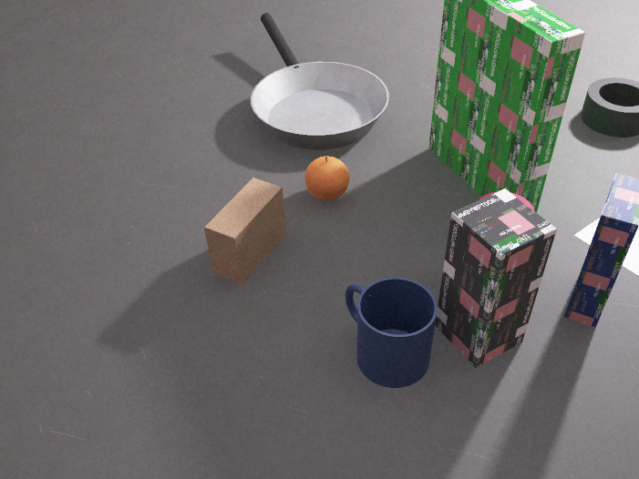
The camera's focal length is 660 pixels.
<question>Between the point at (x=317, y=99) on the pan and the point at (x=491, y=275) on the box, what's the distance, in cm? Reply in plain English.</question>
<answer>64.8 cm</answer>
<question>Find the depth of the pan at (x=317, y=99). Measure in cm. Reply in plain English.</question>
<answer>It's roughly 122.9 cm from the lens.</answer>
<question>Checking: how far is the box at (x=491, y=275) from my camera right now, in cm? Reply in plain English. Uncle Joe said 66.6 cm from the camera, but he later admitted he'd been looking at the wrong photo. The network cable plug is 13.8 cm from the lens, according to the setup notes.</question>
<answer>I'd estimate 68.1 cm.</answer>
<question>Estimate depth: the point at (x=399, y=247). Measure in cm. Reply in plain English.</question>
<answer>That's 94.1 cm.</answer>
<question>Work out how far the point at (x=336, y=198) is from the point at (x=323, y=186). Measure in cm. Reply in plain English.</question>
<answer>It's about 3.6 cm.</answer>
